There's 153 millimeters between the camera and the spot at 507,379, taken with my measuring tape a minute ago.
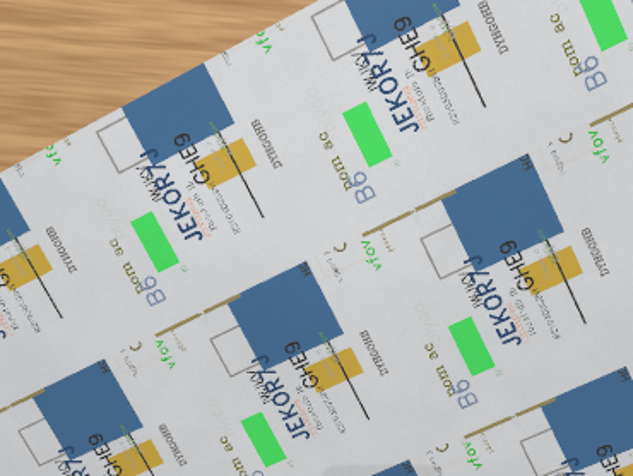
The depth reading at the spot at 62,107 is 145 millimeters.
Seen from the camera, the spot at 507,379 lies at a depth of 153 millimeters.
